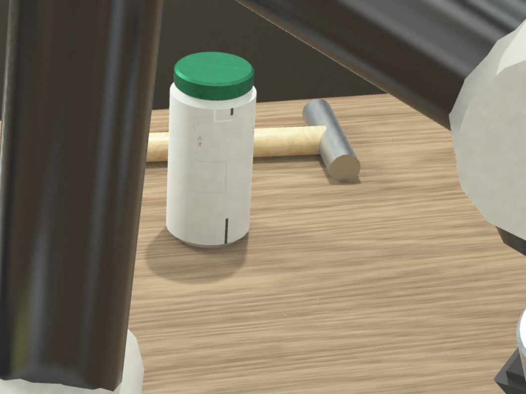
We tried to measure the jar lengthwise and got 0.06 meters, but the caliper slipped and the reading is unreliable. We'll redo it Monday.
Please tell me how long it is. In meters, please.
0.15
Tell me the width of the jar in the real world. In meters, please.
0.07
